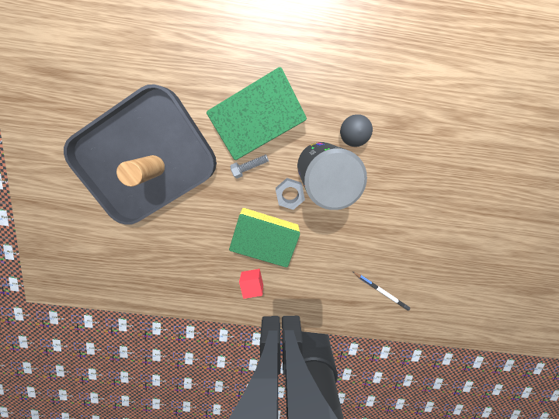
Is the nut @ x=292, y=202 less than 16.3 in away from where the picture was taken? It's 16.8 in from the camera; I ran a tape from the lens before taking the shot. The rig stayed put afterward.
no

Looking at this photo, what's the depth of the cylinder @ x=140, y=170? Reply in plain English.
The depth of the cylinder @ x=140, y=170 is 13.7 in.

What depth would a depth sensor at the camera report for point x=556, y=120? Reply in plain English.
Relative to the camera, point x=556, y=120 sits at a depth of 16.1 in.

